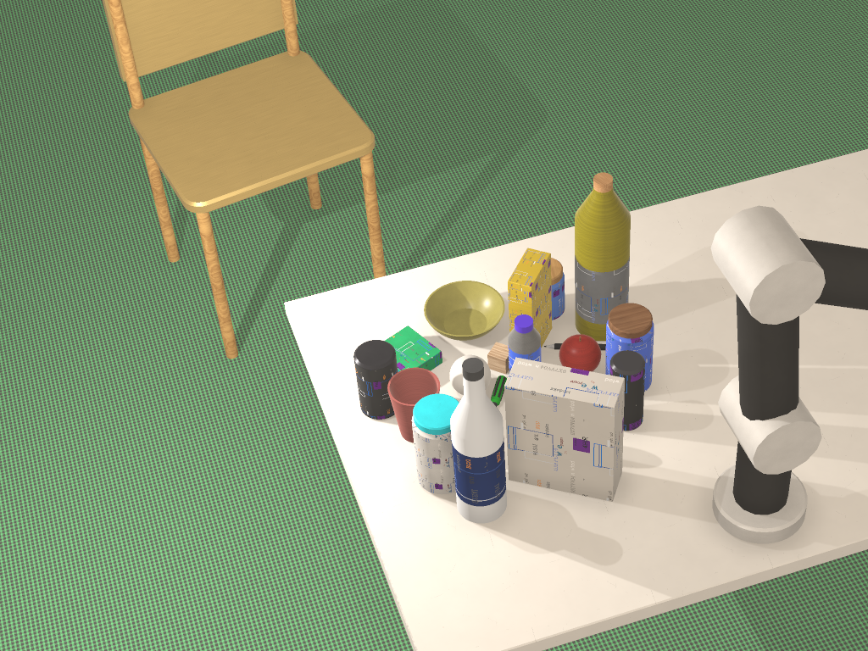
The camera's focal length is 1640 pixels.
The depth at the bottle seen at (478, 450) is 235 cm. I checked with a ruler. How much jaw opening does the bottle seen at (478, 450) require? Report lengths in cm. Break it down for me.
Distance from the camera = 235.0 cm, as given
Edges: (452, 442), (503, 439)
Size in pixels = √((503 - 452)² + (442 - 439)²) = 51 px
Real size = distance from the camera × size in pixels / focal length = 235.0 × 51 / 1640 = 7.3 cm
